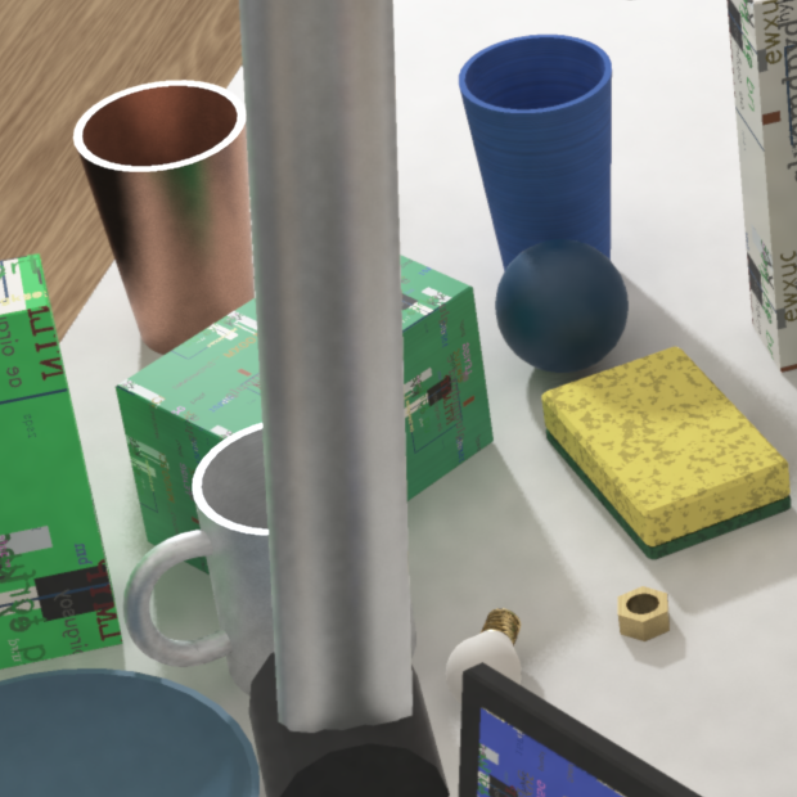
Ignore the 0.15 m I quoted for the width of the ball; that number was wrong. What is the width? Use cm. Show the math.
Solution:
Distance from the camera ≈ 150.8 cm
Edges: (495, 305), (627, 305)
Size in the image = 627 - 495 = 132 px
Focal length ≈ 3590 px
True size = distance from the camera * size in the image / focal length = 150.8 * 132 / 3590 = 5.5 cm
